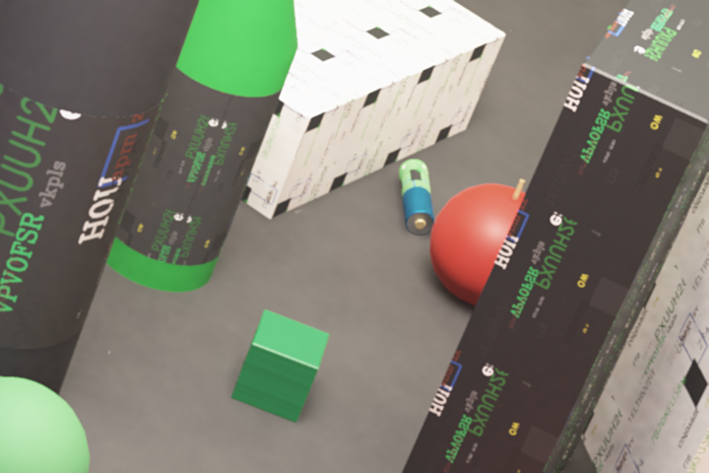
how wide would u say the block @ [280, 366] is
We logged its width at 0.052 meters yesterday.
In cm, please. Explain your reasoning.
Real span = 5.2 cm (given)
So the width is 5.2 cm.
